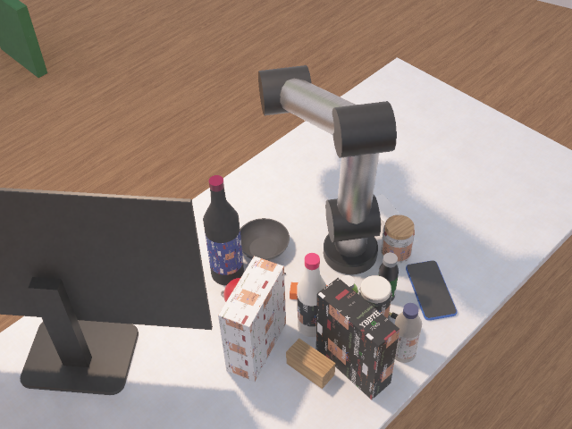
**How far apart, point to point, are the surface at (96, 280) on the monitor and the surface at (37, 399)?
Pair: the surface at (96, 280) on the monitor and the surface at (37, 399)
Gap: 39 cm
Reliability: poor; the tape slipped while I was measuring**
34 cm

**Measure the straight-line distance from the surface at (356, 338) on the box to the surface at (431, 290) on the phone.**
33 cm

